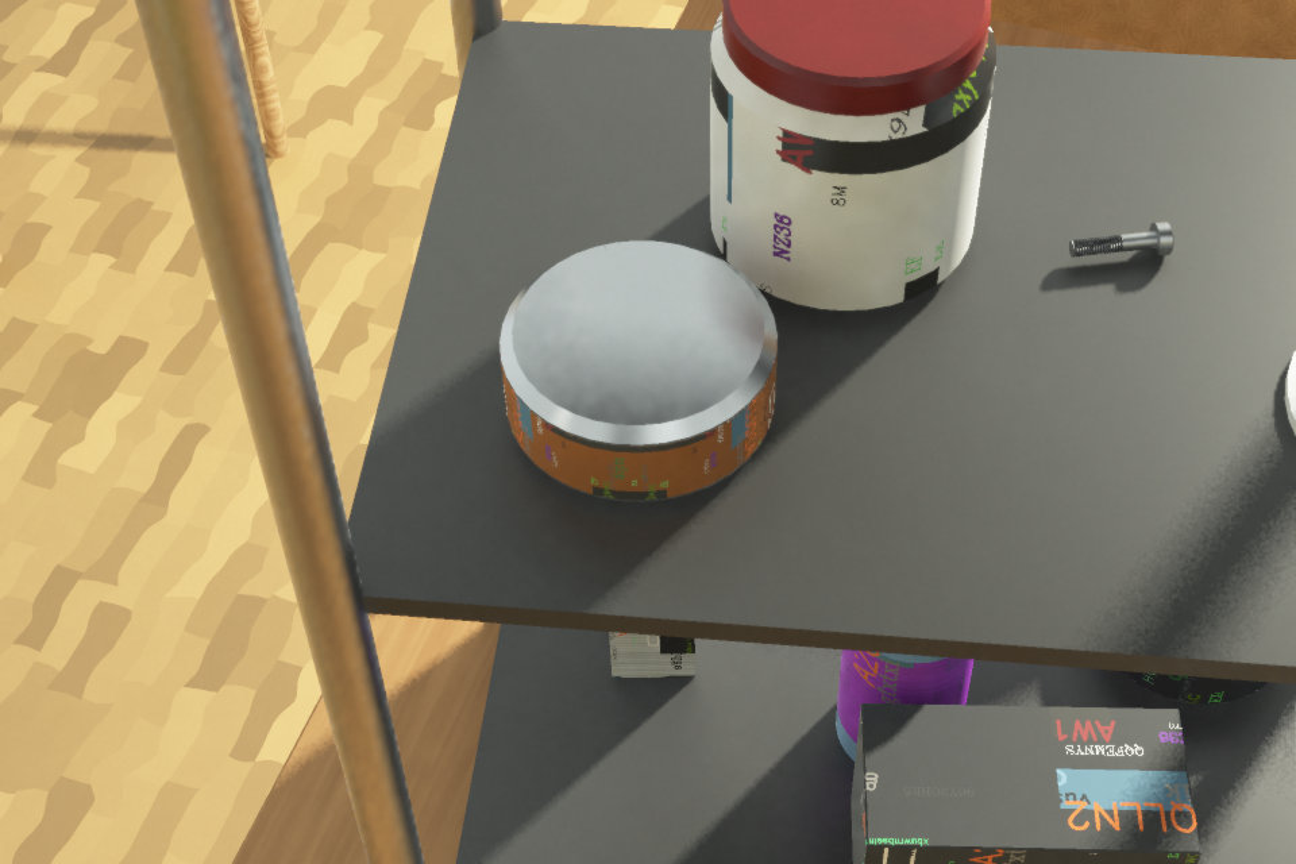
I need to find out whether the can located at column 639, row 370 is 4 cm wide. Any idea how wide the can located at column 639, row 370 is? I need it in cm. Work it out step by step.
Depth ≈ 60.4 cm
Edges: (502, 371), (775, 371)
Size in pixels = 775 - 502 = 273 px
Focal length ≈ 2010 px
Actual size = depth × size in pixels / focal length = 60.4 × 273 / 2010 = 8.2 cm
